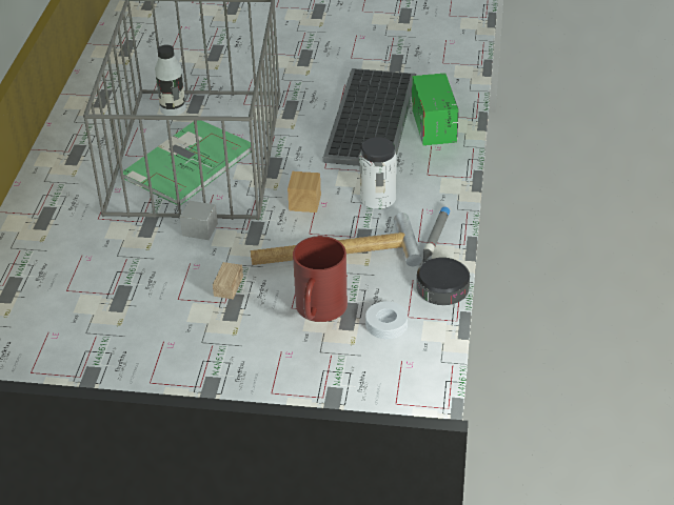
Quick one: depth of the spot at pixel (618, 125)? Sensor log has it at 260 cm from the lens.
260 cm

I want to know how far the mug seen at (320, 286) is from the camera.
149 cm

